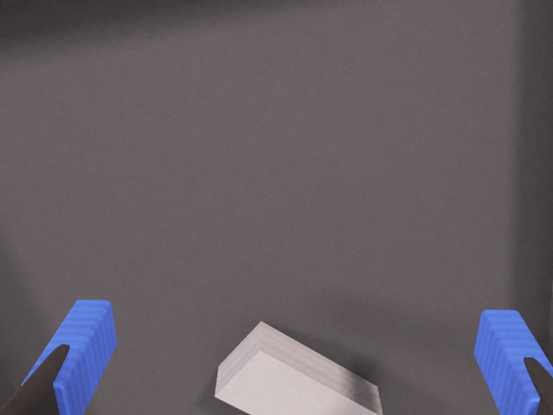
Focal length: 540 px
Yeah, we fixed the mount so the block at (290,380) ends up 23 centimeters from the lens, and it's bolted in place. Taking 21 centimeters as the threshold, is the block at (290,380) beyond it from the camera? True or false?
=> True
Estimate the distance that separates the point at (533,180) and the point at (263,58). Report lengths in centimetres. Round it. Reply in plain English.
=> 11 centimeters
